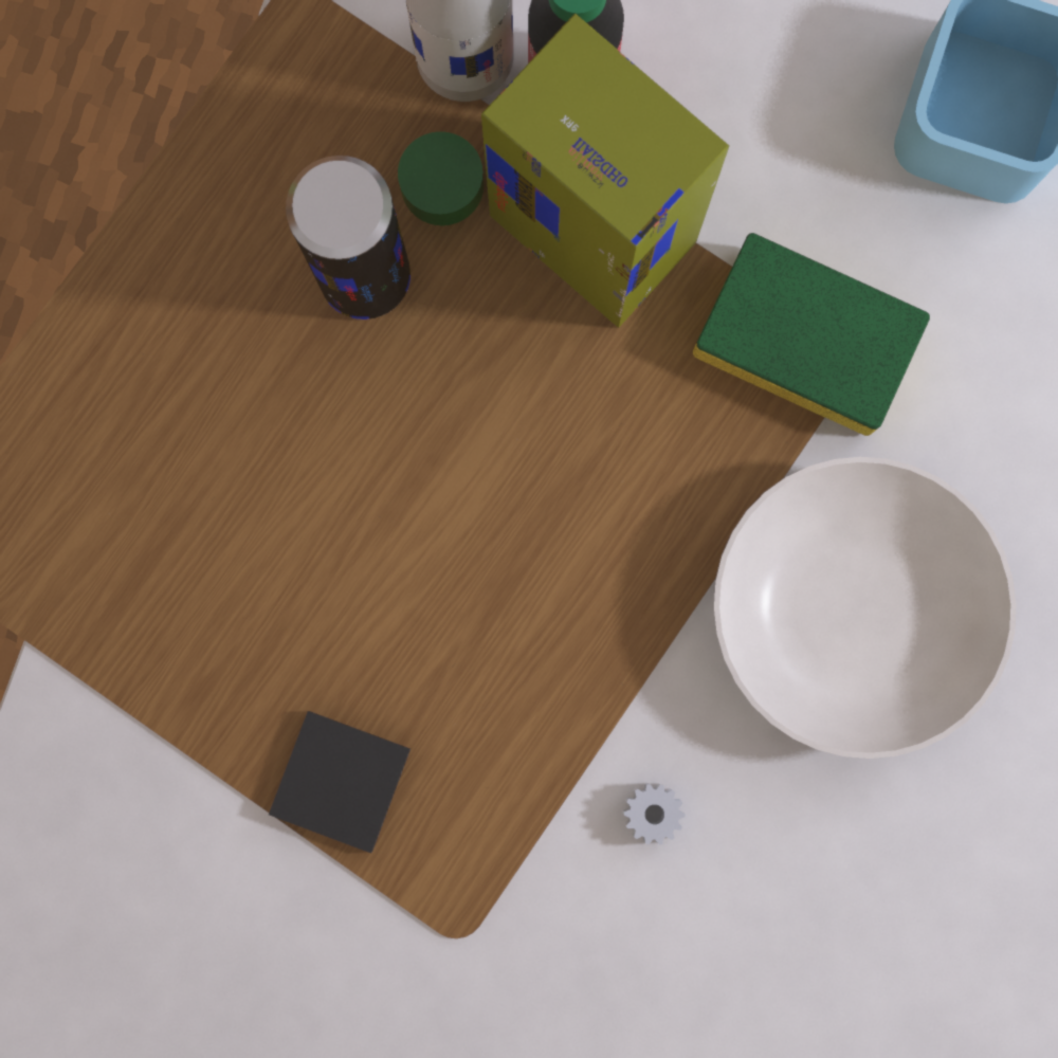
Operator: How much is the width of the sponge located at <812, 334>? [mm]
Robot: I'd say 77 millimetres.
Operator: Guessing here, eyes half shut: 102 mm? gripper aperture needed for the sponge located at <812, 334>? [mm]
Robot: 77 millimetres, roughly.
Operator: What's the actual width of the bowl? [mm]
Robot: 163 millimetres, roughly.
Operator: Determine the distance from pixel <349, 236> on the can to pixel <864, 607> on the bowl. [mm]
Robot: Roughly 354 millimetres.
